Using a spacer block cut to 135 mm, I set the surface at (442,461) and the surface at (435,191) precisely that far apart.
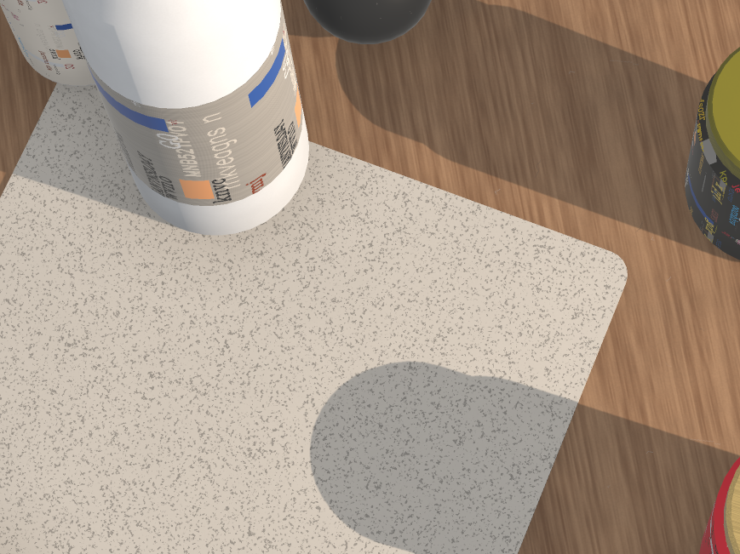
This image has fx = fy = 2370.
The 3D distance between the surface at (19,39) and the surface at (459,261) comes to 239 mm.
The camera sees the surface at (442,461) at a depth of 1102 mm.
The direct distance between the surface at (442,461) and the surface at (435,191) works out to 135 mm.
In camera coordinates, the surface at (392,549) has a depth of 1090 mm.
